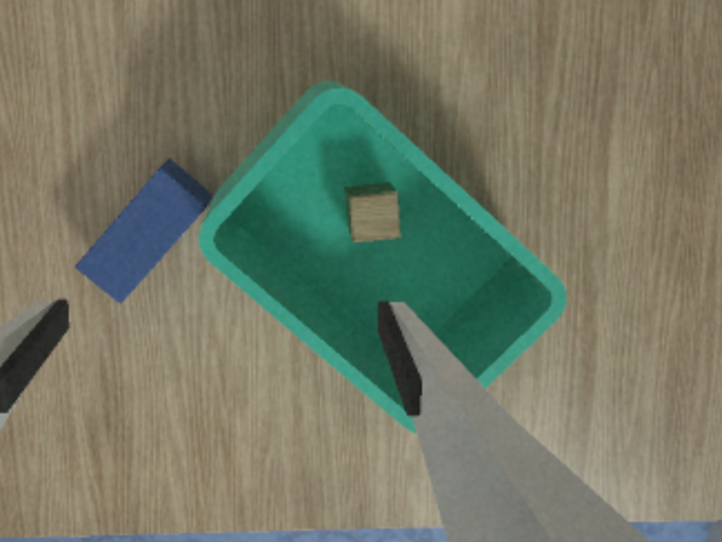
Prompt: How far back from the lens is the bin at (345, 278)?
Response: 416 mm.

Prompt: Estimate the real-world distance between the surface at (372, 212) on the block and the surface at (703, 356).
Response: 238 mm.

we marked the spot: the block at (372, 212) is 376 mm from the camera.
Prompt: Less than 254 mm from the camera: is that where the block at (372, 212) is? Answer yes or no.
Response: No.

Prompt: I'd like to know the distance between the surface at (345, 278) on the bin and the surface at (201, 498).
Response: 178 mm.

